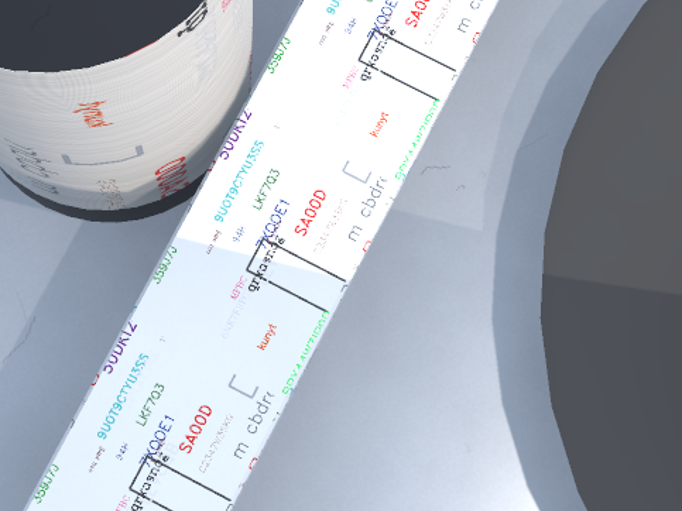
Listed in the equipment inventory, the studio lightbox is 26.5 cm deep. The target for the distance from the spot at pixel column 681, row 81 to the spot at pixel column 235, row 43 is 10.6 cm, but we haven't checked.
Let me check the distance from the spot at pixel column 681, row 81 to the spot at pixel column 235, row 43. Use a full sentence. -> As the crow flies, the spot at pixel column 681, row 81 to the spot at pixel column 235, row 43 is 12.6 cm.
